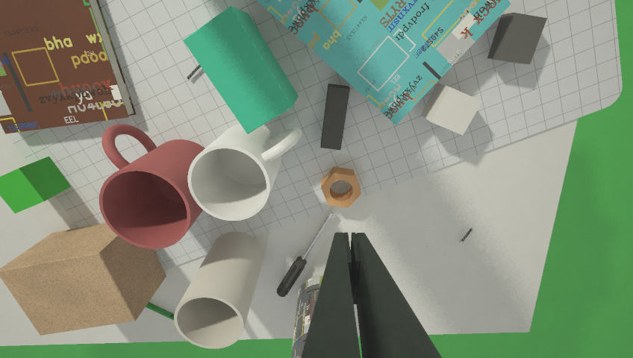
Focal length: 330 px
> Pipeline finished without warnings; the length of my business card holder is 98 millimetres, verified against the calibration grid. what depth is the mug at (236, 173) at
About 373 millimetres.
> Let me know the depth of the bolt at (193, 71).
About 332 millimetres.
